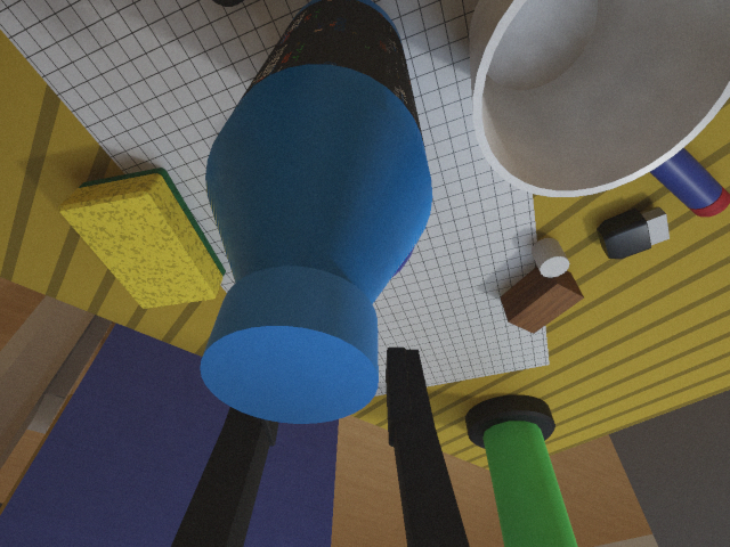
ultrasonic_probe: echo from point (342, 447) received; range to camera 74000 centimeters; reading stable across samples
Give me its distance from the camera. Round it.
I think there's been a mix-up: it looks like 244 centimeters, not 74000 centimeters.

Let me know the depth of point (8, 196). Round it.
about 26 centimeters

